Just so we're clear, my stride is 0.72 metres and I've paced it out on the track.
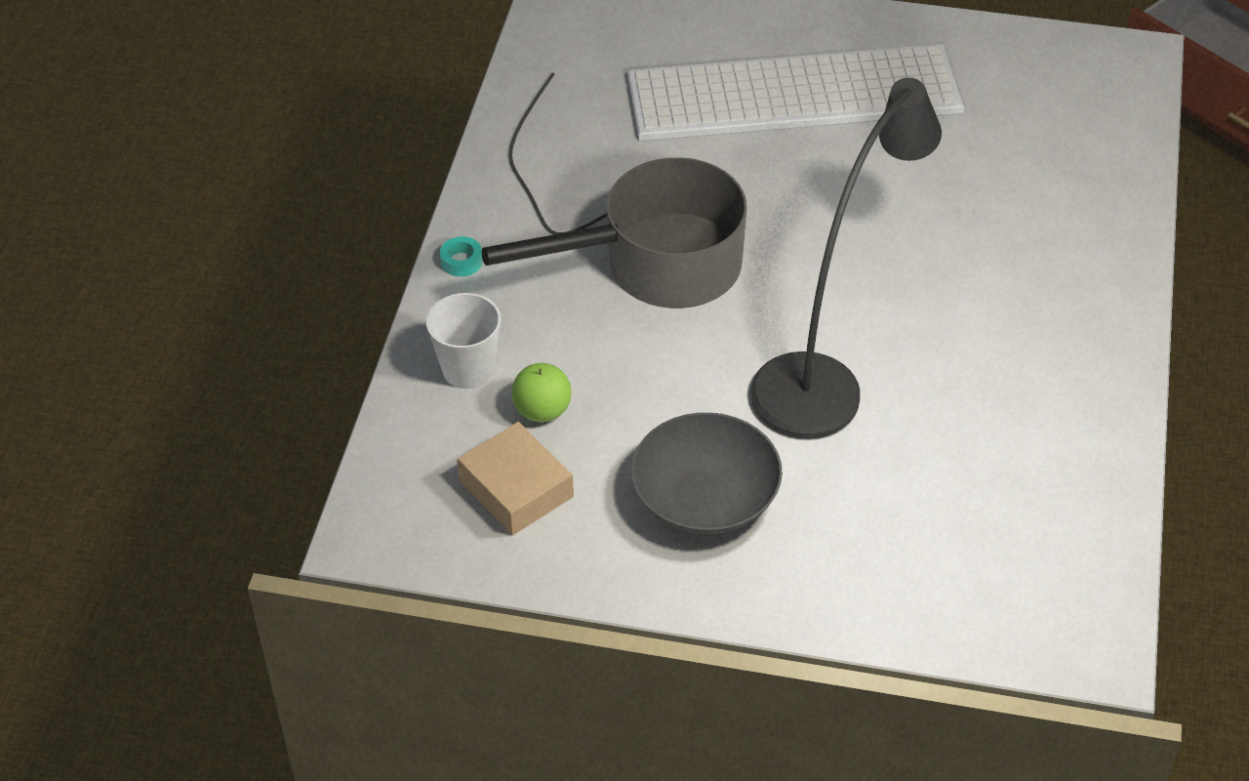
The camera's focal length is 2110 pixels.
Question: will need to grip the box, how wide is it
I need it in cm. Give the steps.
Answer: Depth ≈ 236.1 cm
Opposite edges: (482, 443), (548, 511)
Size in pixels = √((548 − 482)² + (511 − 443)²) = 95 px
Real size = depth × size in pixels / focal length = 236.1 × 95 / 2110 = 10.6 cm
